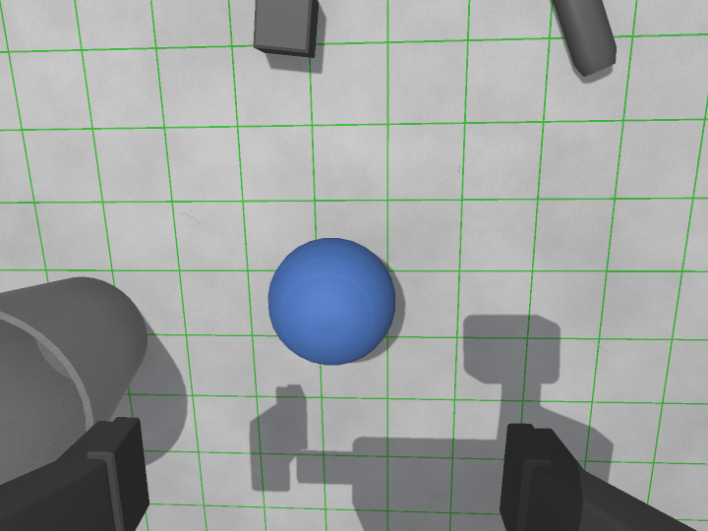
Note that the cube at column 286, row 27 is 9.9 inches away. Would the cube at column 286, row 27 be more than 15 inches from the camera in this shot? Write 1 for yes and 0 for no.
0
